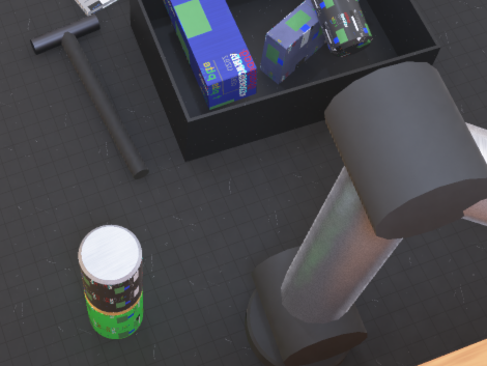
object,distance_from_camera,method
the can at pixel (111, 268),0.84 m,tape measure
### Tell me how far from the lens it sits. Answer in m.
0.84

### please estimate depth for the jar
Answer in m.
1.04

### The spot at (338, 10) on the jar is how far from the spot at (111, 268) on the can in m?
0.41

